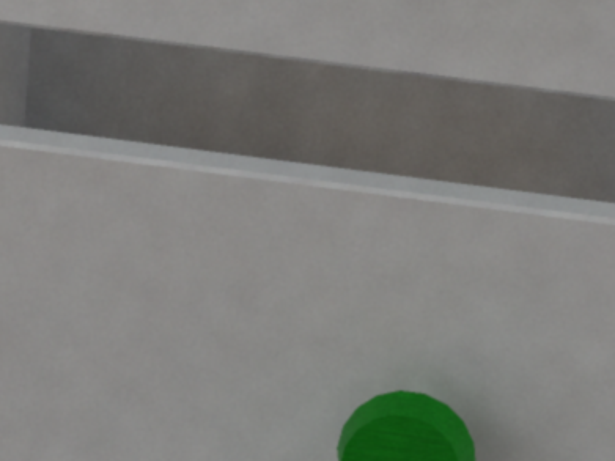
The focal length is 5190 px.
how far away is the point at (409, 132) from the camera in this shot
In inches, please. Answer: 51.2 in
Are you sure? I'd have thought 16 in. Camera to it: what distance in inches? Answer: 51.2 in
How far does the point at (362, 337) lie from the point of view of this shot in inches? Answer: 41 in
